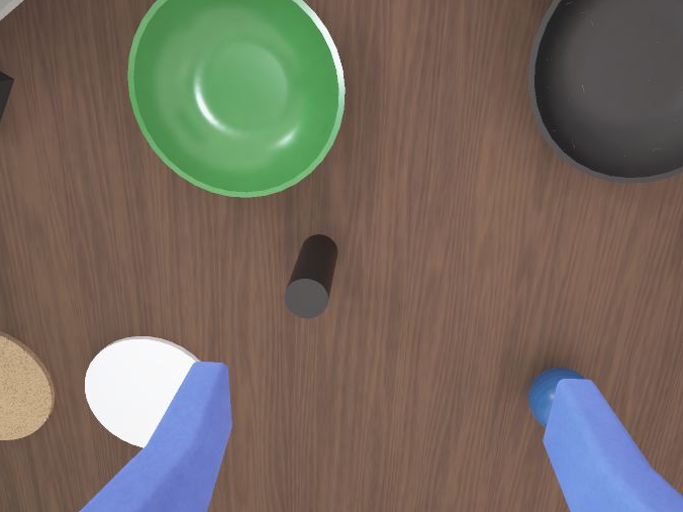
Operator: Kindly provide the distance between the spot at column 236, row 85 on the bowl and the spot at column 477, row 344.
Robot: 0.215 m
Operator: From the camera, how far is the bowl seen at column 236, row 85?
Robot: 0.308 m
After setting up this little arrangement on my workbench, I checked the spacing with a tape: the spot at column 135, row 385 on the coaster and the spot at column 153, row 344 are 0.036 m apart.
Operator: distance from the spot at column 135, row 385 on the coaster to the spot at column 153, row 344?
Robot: 0.036 m
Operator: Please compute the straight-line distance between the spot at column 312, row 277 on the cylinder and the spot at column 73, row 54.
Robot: 0.181 m
